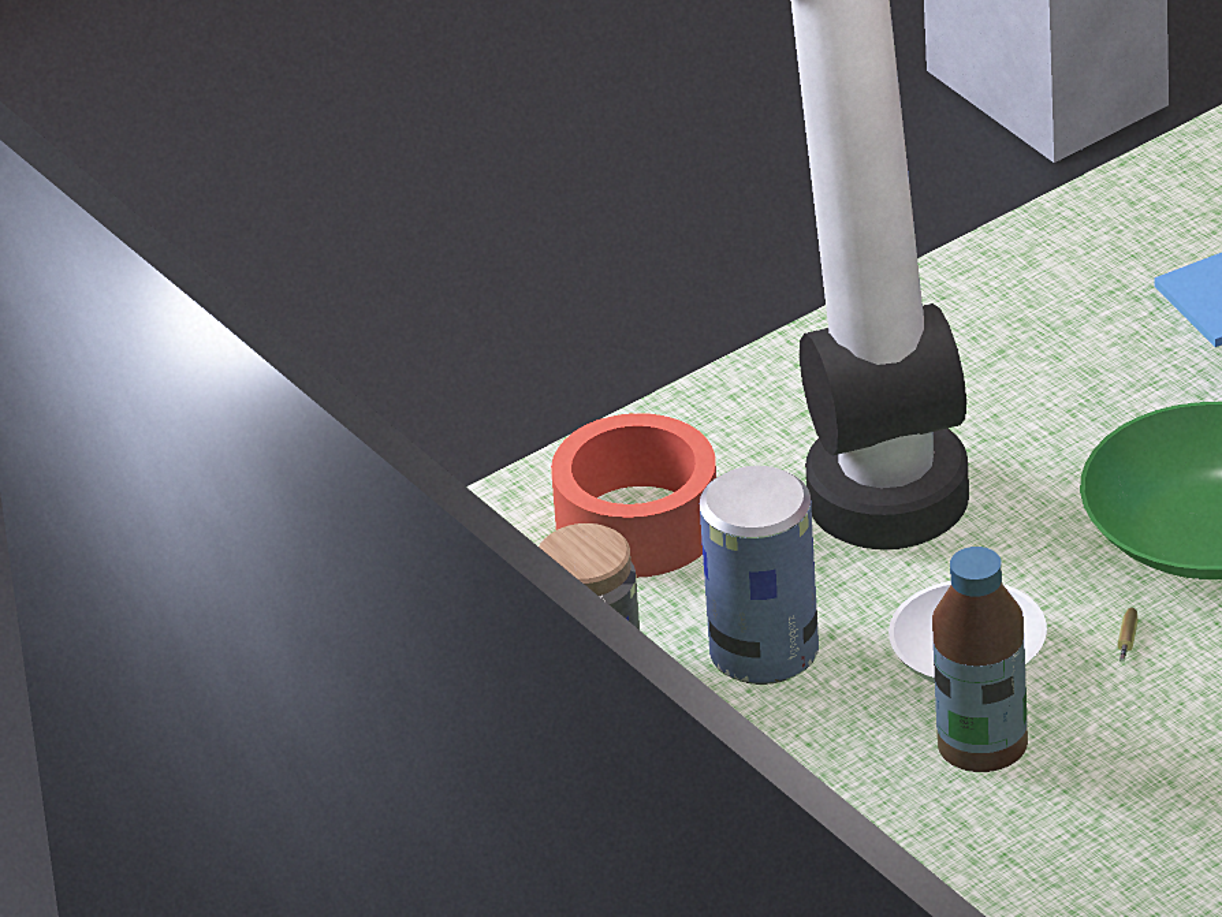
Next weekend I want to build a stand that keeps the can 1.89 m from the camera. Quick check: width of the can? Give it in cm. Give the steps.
Distance from the camera ≈ 474.4 cm
Edge pixels: (703, 578), (814, 572)
Size in the image = √((814 - 703)² + (578 - 572)²) = 111 px
Focal length ≈ 7990 px
True size = distance from the camera × size in the image / focal length = 474.4 × 111 / 7990 = 6.6 cm
